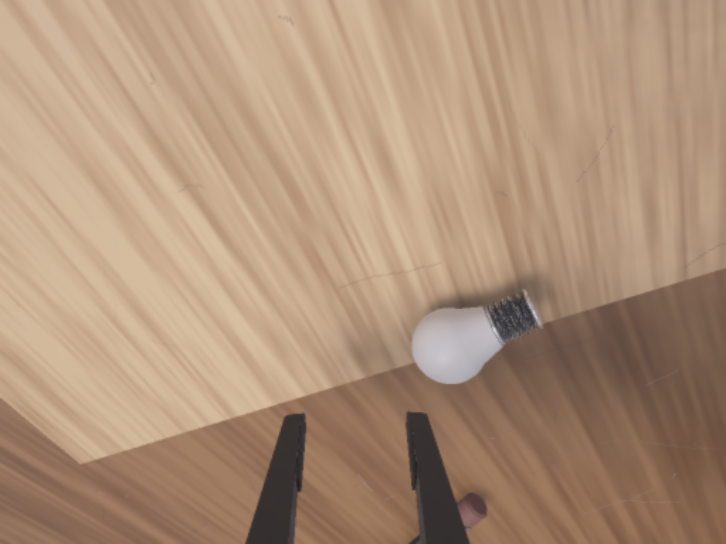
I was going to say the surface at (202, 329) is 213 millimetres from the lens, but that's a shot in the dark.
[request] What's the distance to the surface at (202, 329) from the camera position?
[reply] 162 millimetres
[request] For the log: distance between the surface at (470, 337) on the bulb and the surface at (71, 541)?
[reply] 195 millimetres
